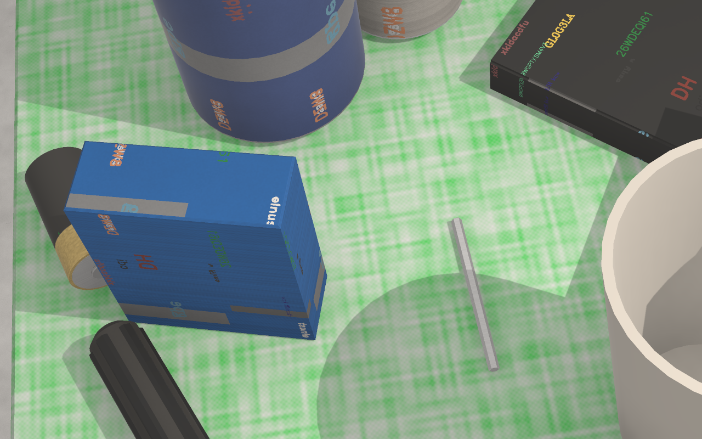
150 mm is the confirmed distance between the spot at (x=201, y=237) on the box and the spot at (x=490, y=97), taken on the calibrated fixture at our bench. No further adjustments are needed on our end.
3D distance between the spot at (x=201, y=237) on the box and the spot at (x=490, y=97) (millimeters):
150
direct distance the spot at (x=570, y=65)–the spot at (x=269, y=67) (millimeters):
113
